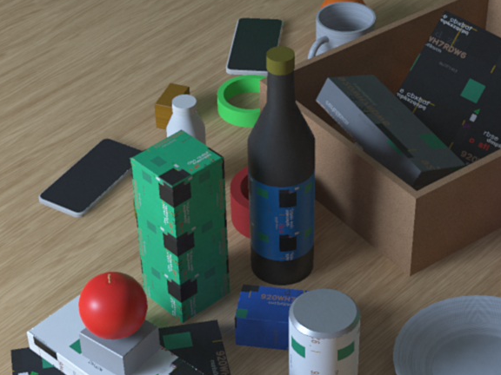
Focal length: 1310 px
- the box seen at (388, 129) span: 0.19m
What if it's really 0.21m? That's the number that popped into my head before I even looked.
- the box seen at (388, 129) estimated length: 0.19m
